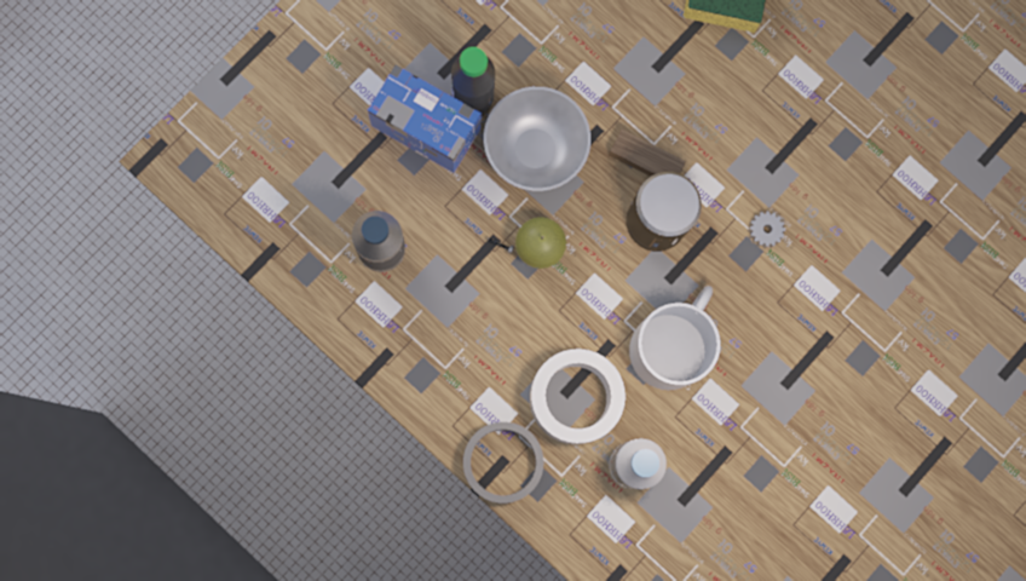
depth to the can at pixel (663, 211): 1.5 m
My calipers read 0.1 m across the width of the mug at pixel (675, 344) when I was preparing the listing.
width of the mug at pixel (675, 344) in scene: 0.1 m
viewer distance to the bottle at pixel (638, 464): 1.4 m
